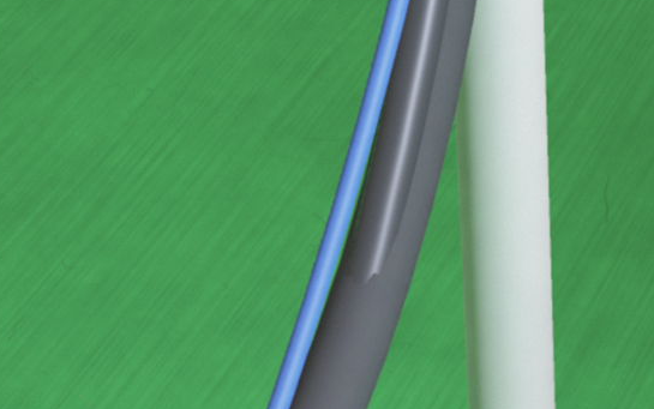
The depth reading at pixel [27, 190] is 106.6 centimetres.
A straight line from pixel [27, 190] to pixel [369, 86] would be 50.3 centimetres long.
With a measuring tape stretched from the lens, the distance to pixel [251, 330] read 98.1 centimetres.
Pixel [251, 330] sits 98.1 centimetres from the camera.
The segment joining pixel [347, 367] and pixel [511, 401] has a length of 9.6 centimetres.
